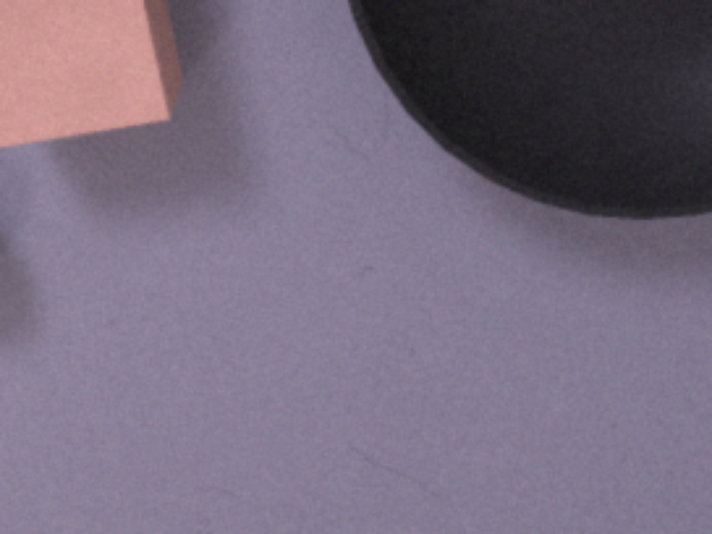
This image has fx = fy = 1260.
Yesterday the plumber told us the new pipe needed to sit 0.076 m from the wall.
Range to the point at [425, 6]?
about 0.336 m
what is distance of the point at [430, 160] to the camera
about 0.372 m
